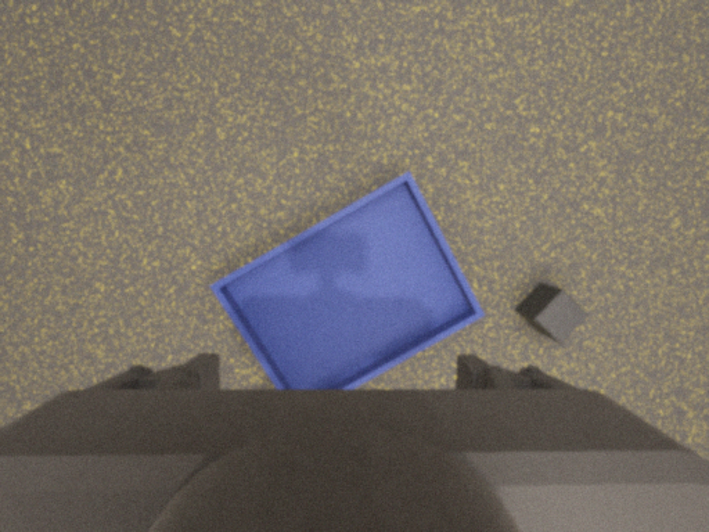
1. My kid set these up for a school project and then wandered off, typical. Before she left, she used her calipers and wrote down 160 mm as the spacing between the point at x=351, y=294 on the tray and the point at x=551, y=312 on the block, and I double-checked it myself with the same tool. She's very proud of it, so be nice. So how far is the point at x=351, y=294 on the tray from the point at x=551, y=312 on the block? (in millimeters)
160 mm
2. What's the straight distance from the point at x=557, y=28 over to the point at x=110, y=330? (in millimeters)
438 mm
